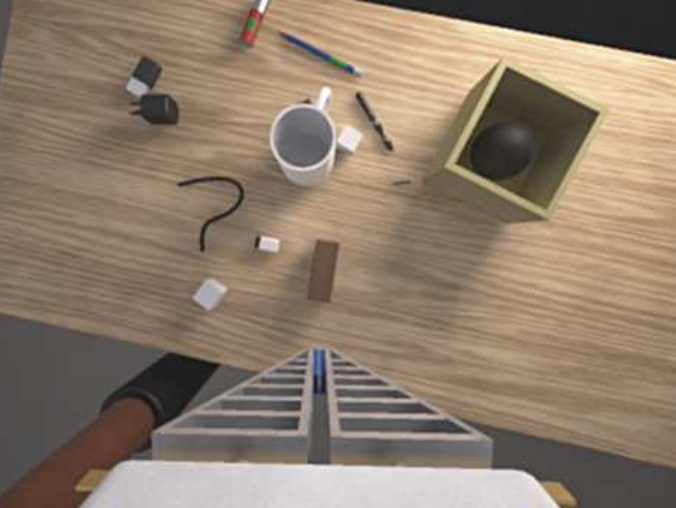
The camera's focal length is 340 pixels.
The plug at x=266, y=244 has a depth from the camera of 17.2 inches.
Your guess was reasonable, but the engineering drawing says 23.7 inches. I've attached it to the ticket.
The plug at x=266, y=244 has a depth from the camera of 23.7 inches.
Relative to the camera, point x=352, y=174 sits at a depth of 24.5 inches.
